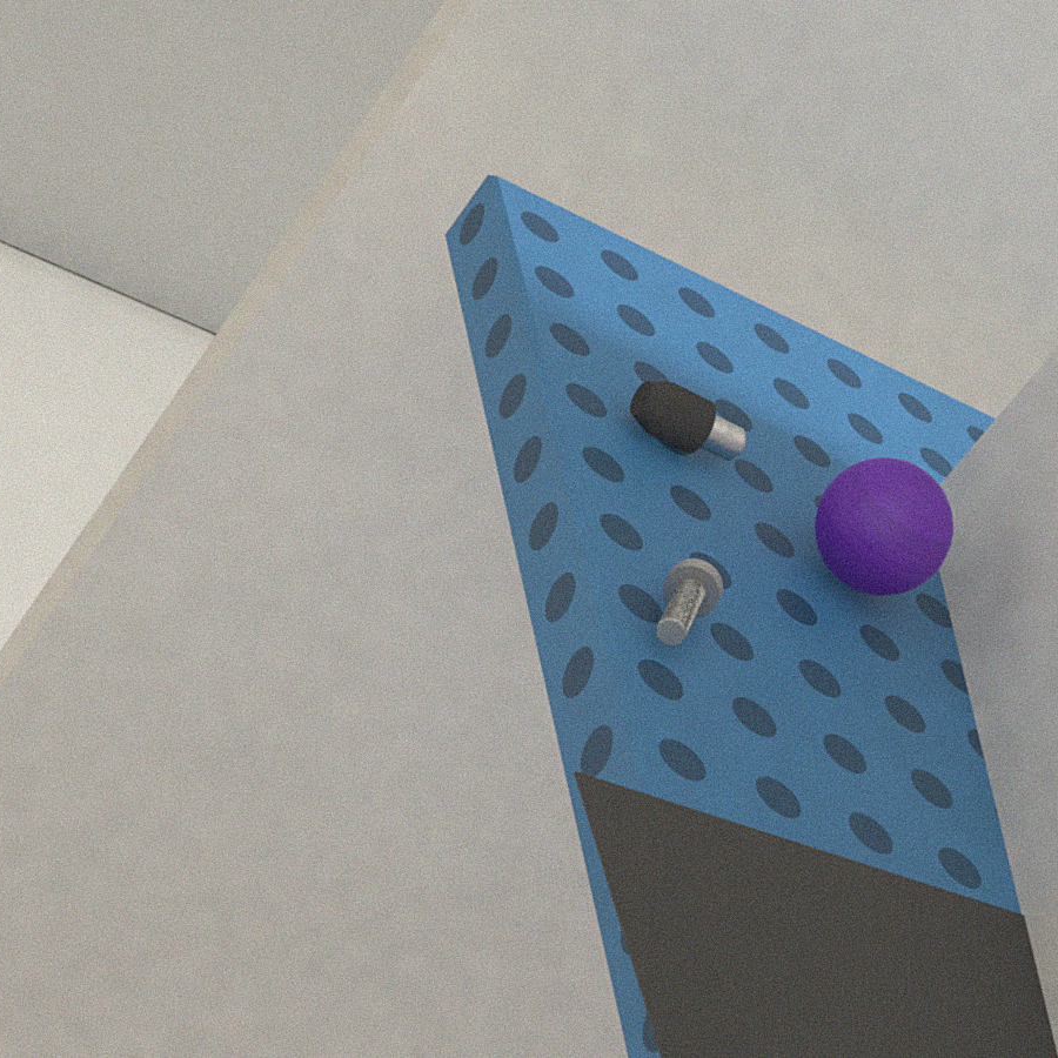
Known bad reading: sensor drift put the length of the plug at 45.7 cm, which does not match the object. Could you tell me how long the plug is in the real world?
Approximately 3.6 cm.
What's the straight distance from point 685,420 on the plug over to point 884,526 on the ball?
My estimate is 6.5 cm.
